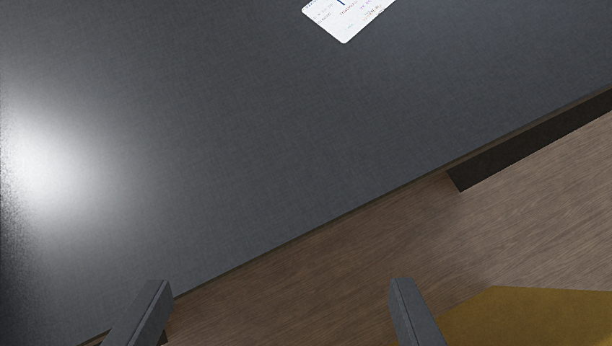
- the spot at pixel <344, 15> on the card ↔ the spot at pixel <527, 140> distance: 75.3 cm
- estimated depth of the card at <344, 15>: 28.6 cm
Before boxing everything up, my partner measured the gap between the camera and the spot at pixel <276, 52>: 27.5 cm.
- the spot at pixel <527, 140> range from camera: 81.5 cm
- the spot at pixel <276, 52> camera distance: 27.5 cm
